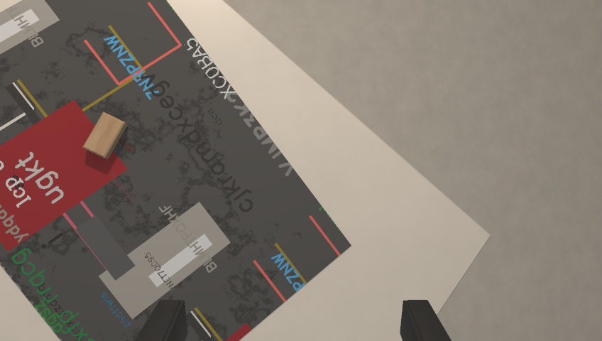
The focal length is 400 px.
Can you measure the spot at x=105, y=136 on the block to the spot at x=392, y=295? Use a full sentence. The 3D distance between the spot at x=105, y=136 on the block and the spot at x=392, y=295 comes to 31.7 centimeters.
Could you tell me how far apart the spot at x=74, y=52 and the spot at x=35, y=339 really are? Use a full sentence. From the spot at x=74, y=52 to the spot at x=35, y=339 it is 25.9 centimeters.
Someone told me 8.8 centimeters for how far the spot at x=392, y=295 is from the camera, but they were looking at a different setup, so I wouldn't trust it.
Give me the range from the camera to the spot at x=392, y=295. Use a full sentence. The camera sees the spot at x=392, y=295 at a depth of 41.1 centimeters.
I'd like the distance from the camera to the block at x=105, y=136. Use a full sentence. In camera coordinates, the block at x=105, y=136 has a depth of 36.1 centimeters.
